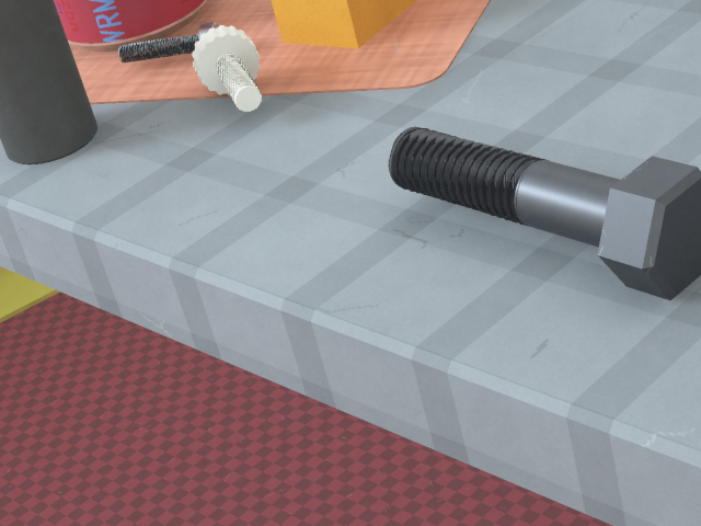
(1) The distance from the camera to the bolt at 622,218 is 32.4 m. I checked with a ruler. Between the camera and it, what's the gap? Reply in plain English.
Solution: 32.4 m can't be right. It looks like about 32.4 centimetres.
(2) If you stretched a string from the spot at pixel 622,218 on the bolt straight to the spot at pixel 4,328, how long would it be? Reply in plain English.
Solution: Estimated: 191.4 centimetres.
